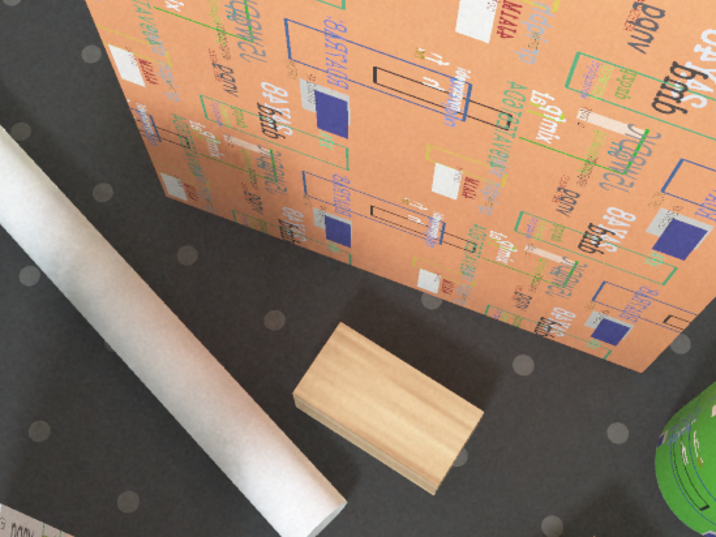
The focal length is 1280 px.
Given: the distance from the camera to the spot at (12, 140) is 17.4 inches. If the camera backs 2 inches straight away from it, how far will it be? 19.4 inches.
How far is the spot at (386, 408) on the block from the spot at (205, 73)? Approx. 5.1 inches.
